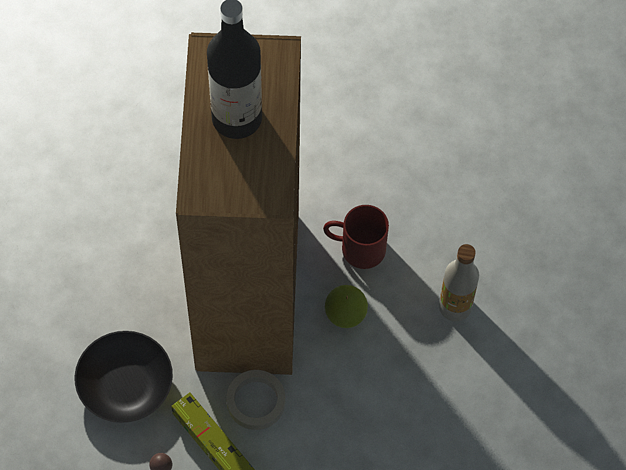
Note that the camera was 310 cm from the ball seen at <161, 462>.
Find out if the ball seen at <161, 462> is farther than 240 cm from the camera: yes
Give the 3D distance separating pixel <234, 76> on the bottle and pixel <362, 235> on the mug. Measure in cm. 84 cm
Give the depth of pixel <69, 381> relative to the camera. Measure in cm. 320 cm
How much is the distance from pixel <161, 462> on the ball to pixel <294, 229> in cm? 47 cm
